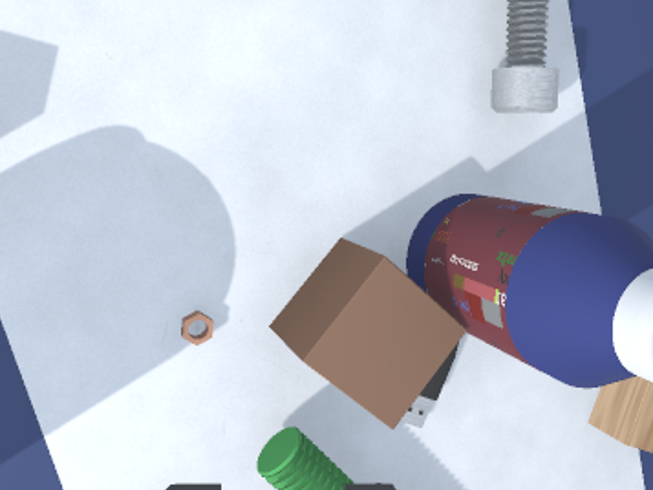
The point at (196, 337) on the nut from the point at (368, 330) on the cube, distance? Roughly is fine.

0.06 metres.

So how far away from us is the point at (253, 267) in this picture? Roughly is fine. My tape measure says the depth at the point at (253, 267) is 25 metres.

It looks closer to 0.24 metres, so I'd double-check that 25 metres.

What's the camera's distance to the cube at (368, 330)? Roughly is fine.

0.22 metres.

